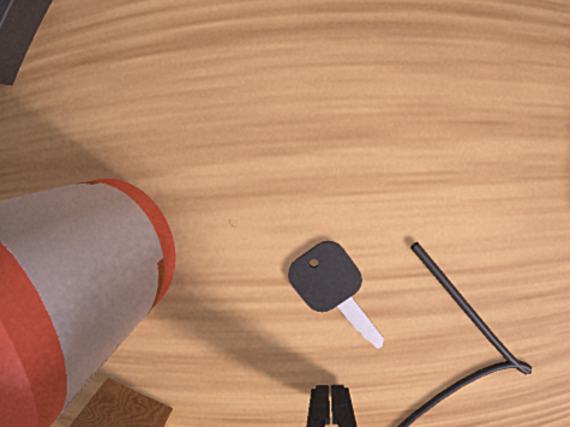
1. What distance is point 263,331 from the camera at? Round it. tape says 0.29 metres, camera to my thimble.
~0.17 metres
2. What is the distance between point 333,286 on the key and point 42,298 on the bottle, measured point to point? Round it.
~0.12 metres
